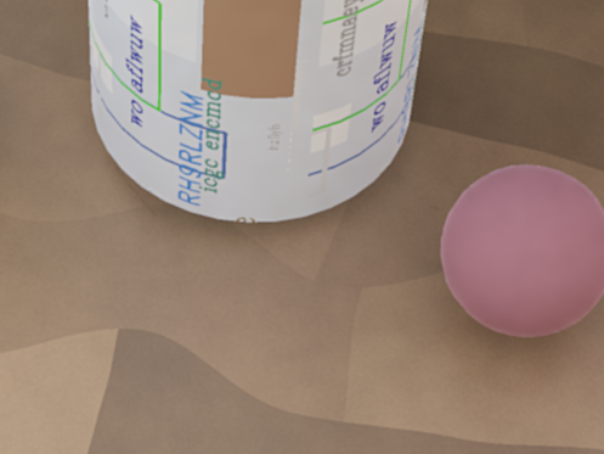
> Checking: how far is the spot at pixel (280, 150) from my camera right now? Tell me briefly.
52.5 cm.
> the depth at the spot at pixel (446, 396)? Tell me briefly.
52.6 cm.
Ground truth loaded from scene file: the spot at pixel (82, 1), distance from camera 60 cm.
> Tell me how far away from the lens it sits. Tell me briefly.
From what you told me, 60 cm.
